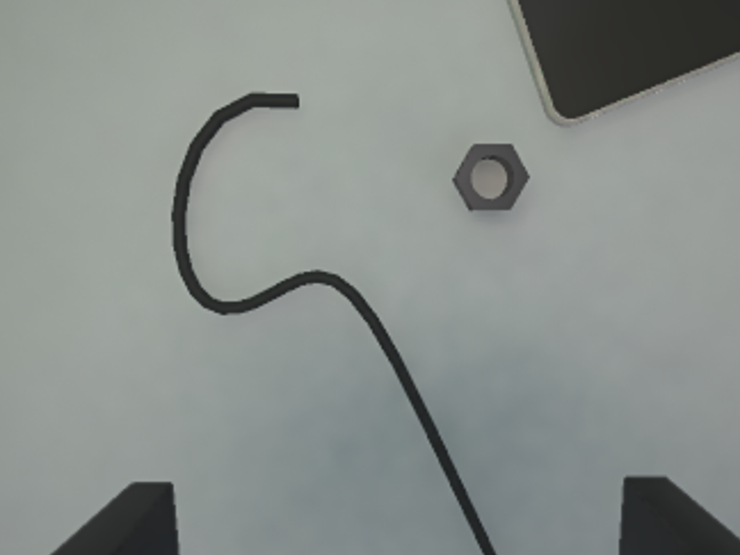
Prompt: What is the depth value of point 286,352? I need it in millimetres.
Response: 234 millimeters

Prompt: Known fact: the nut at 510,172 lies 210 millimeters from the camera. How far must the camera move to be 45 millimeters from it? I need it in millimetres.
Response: 165 millimeters

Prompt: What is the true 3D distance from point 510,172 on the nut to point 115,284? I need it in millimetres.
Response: 175 millimeters

